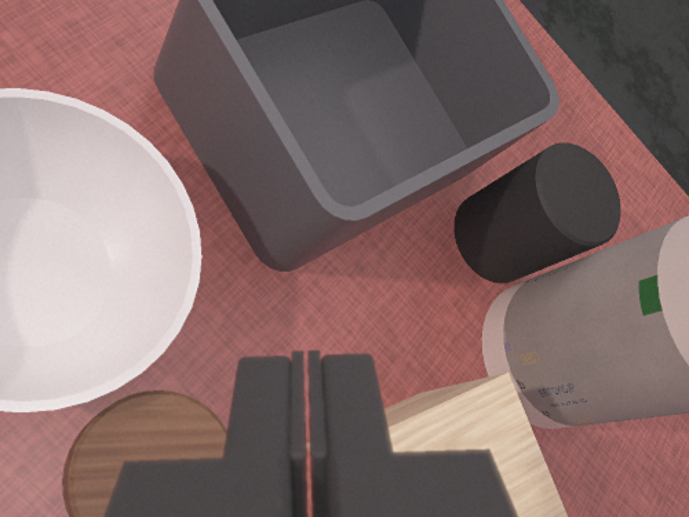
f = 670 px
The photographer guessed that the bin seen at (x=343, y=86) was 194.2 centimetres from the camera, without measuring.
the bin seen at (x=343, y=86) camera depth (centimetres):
30.9
